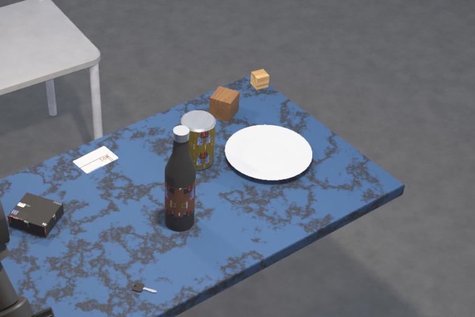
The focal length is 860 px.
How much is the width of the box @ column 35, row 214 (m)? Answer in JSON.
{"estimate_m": 0.09}
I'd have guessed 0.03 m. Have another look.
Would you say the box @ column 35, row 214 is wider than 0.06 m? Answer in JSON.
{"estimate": true}
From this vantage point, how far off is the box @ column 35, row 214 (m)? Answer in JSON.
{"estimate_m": 1.71}
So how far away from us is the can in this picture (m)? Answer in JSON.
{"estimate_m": 1.78}
